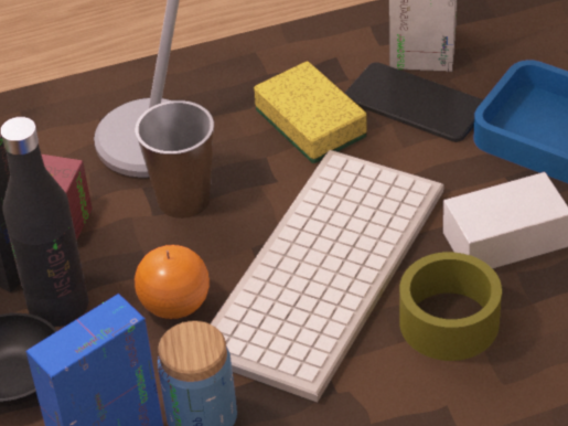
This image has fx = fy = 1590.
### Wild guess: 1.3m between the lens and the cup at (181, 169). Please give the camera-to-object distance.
1.58m.

